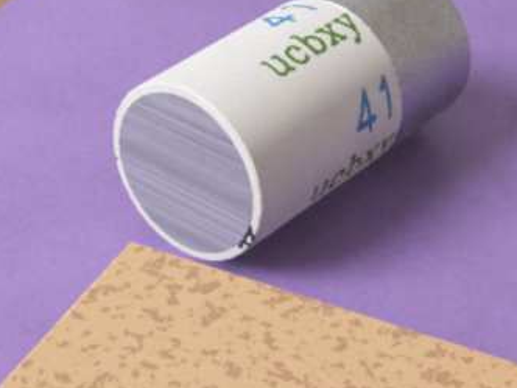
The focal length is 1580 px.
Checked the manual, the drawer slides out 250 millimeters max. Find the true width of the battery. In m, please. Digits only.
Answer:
0.025
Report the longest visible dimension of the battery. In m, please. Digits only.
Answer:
0.055
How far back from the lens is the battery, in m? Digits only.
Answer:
0.206
